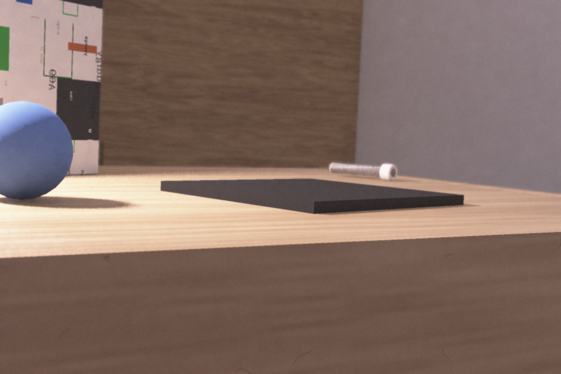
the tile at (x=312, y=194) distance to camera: 28.6 cm
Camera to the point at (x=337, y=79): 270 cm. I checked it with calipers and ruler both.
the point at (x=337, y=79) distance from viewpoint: 270 cm
